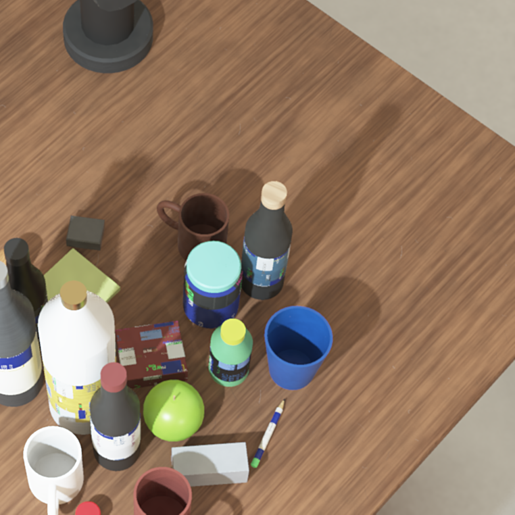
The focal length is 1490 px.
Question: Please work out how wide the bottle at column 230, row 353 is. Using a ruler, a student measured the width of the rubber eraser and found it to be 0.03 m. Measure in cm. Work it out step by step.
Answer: Depth ≈ 186.6 cm
Edges: (210, 350), (250, 355)
Apparent span = sqrt((250 - 210)^2 + (355 - 350)^2) = 40 px
Real span = depth * apparent span / focal length = 186.6 * 40 / 1490 = 5.0 cm
